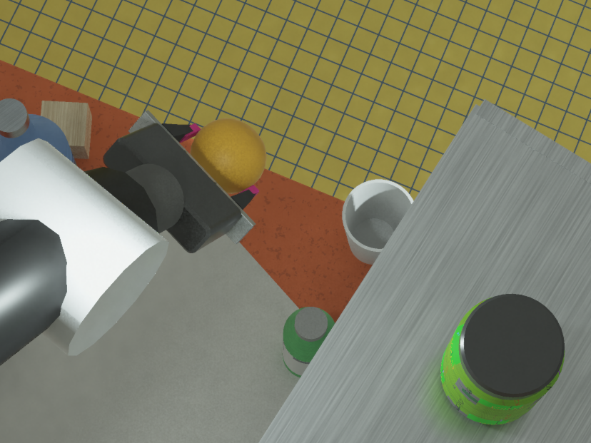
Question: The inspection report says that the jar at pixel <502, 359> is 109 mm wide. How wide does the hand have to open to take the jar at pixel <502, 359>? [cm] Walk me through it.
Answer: Actual span ≈ 10.9 cm (from the question)
Answer: 10.9 cm
